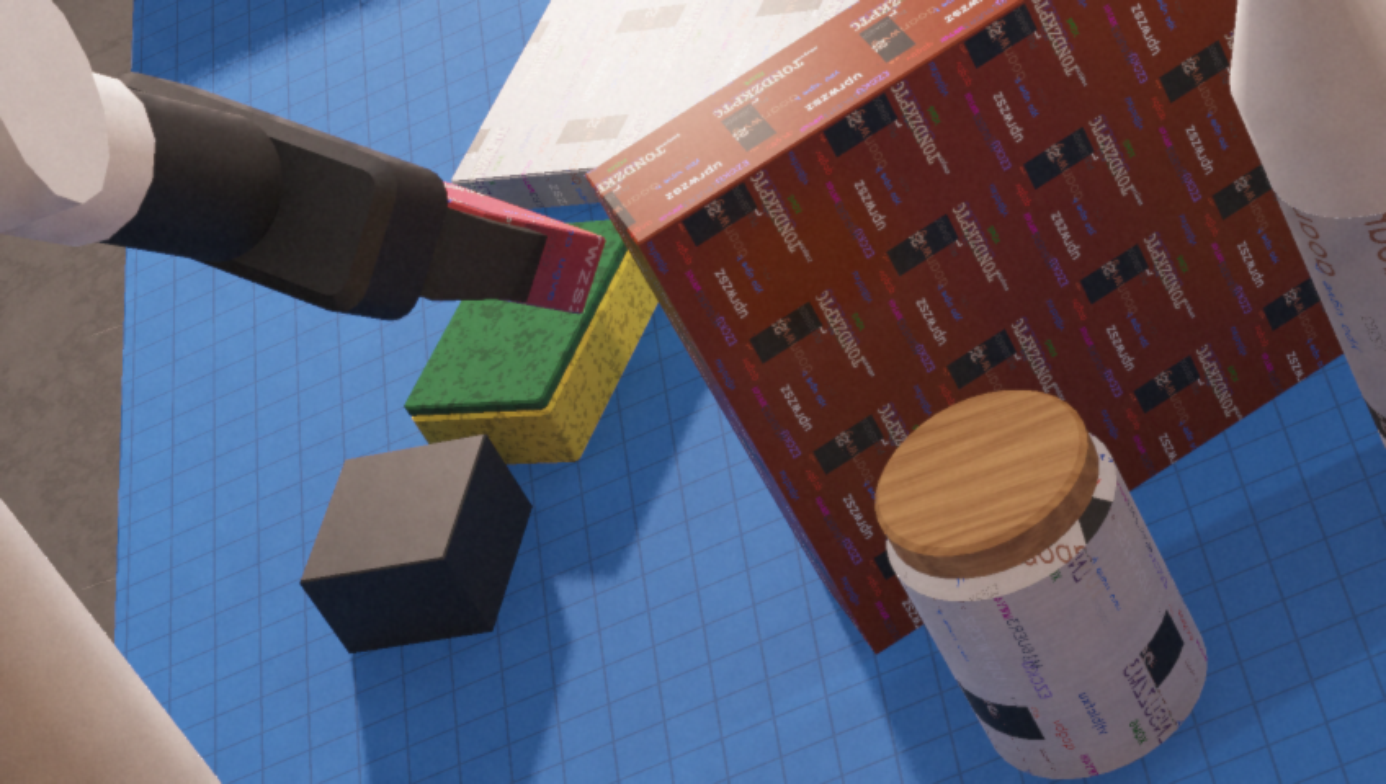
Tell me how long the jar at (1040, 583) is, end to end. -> Roughly 0.131 meters at its longest.
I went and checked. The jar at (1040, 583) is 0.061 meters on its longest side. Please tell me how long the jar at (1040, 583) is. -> No need to estimate: it's 0.061 meters.
